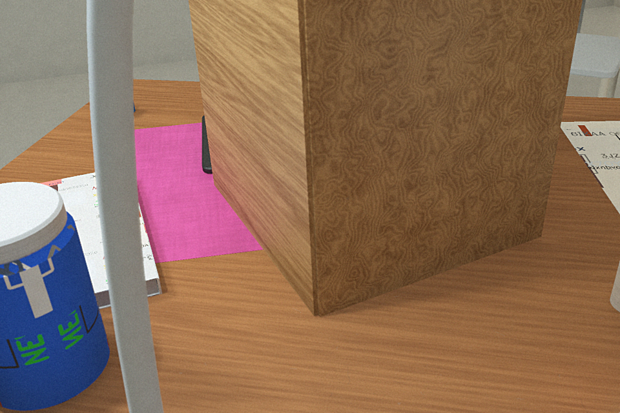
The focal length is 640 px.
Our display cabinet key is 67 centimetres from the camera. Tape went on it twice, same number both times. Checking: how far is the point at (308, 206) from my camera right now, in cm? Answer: 44.1 centimetres
